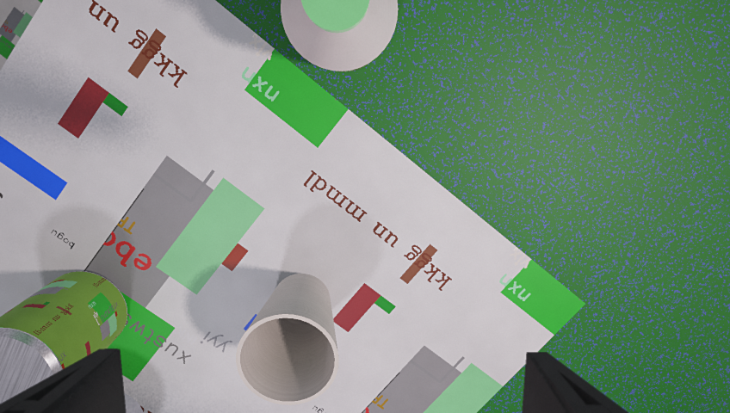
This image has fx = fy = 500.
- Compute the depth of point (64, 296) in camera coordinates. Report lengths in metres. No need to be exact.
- Approximately 0.39 m.
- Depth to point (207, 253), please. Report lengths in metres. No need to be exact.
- Approximately 0.44 m.
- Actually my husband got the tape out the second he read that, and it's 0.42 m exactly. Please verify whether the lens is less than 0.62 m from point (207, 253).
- Yep.
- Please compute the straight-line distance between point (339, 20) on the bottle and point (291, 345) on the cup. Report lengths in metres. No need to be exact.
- Approximately 0.28 m.
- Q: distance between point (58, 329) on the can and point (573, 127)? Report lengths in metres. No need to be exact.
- Approximately 0.41 m.
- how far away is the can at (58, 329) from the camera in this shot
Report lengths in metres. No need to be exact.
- Approximately 0.34 m.
